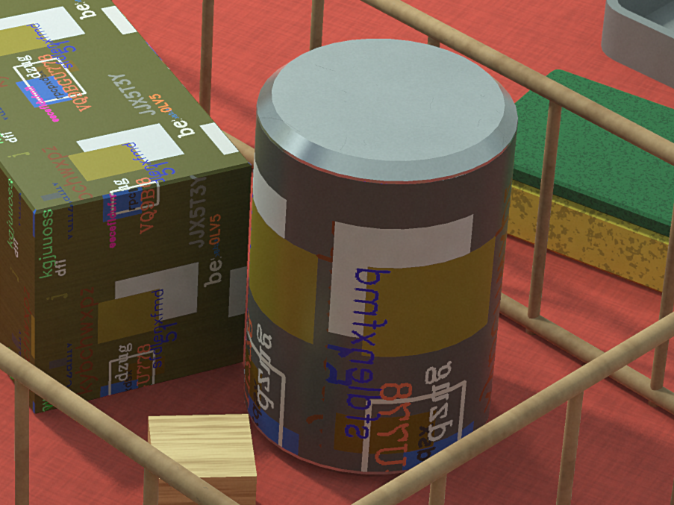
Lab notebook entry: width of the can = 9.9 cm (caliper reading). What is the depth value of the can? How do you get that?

True span ≈ 9.9 cm (your figure)
Edge pixels: (250, 245), (503, 269)
Span in the image = √((503 − 250)² + (269 − 245)²) = 254 px
Focal length ≈ 3250 px
Distance = focal length × true span ÷ span in the image = 3250 × 9.9 ÷ 254 = 126.7 cm
